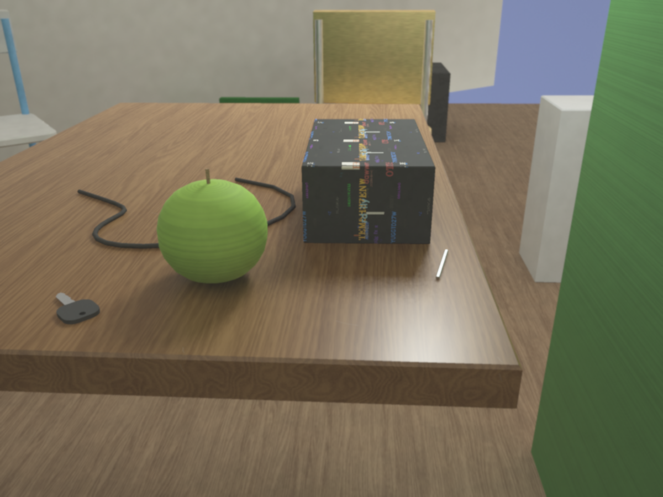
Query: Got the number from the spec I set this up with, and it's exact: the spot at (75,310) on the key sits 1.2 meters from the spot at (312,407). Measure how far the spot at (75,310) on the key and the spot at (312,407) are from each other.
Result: 1.2 meters
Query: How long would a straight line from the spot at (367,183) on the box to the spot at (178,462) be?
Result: 1.106 meters
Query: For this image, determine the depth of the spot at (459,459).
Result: 1.361 meters
